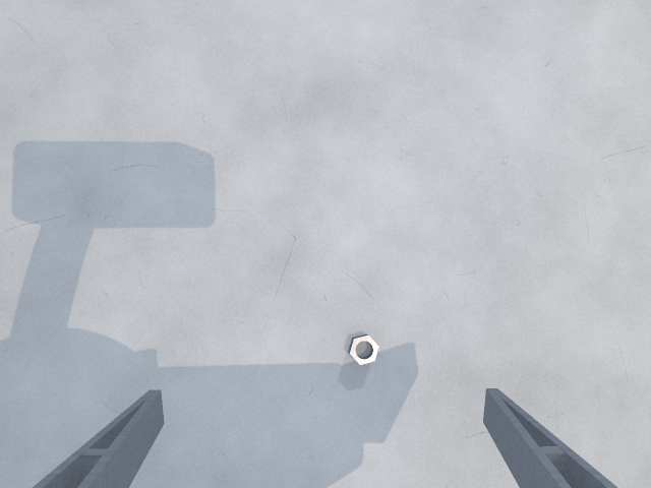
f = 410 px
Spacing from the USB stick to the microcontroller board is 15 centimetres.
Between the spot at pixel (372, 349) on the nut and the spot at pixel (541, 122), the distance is 11.8 centimetres.
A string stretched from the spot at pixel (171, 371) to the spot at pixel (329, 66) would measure 13.4 centimetres.
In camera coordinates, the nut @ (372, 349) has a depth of 15 centimetres.
